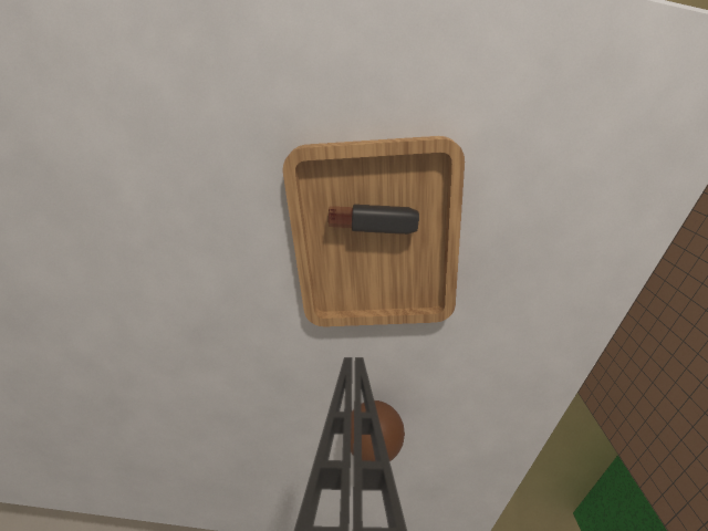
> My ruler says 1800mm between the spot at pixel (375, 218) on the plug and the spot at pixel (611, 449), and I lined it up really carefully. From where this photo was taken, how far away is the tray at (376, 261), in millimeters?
261mm
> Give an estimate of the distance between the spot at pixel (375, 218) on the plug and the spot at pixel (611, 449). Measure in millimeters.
1800mm
